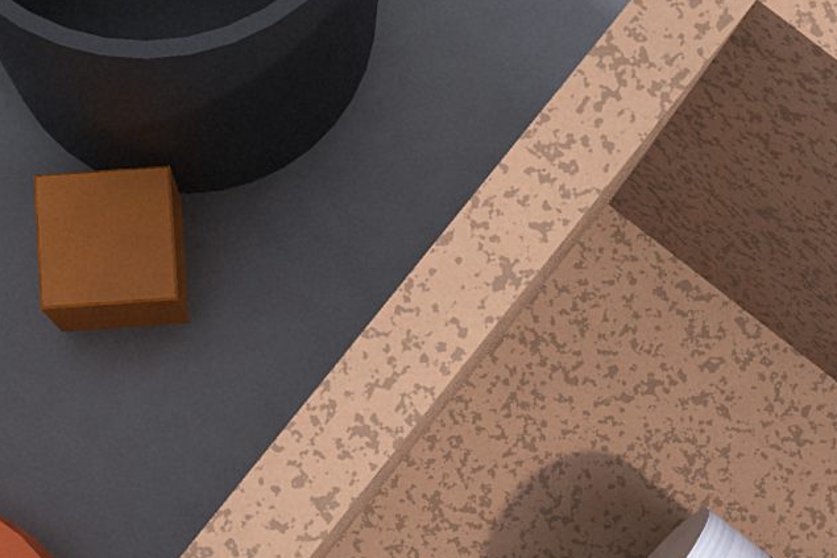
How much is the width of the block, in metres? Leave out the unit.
0.029
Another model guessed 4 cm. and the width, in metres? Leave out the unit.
0.029
